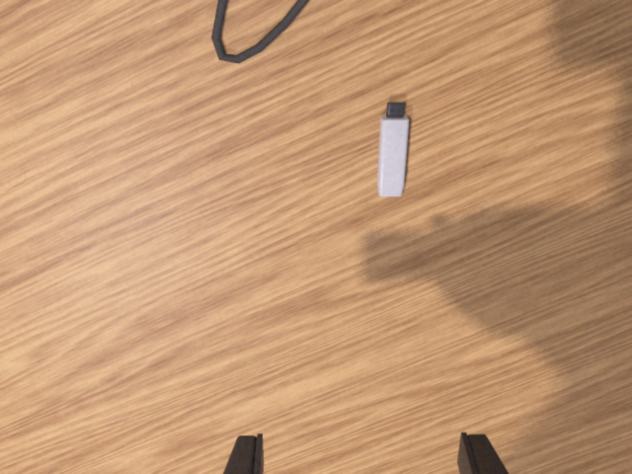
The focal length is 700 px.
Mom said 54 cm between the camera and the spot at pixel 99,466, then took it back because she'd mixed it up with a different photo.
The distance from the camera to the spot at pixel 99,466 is 43.9 cm.
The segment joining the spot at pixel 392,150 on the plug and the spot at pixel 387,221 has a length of 4.4 cm.
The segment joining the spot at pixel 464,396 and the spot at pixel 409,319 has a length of 7.1 cm.
